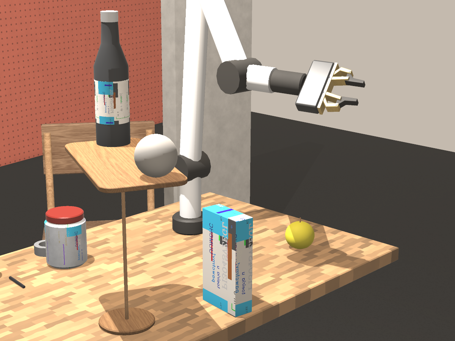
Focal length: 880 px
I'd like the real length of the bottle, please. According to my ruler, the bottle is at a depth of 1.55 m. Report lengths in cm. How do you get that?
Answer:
Depth ≈ 155.0 cm (given)
Edges: (109, 10), (113, 146)
Size in pixels = √((113 - 109)² + (146 - 10)²) = 136 px
True size = depth · size in pixels / focal length = 155.0 · 136 / 880 = 24.0 cm
